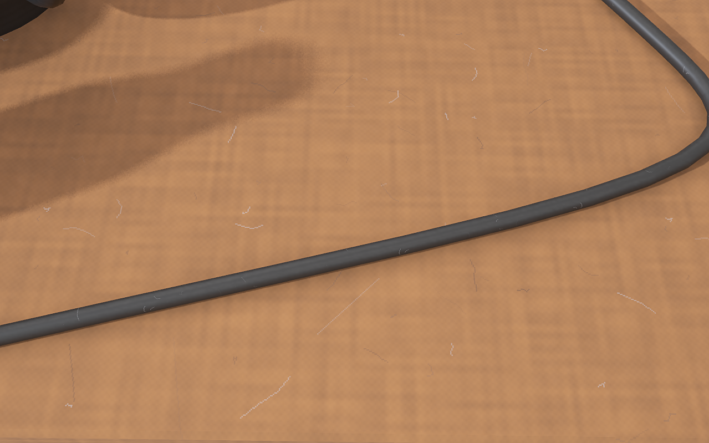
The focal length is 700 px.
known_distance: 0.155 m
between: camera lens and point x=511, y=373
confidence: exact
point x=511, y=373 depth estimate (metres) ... 0.155
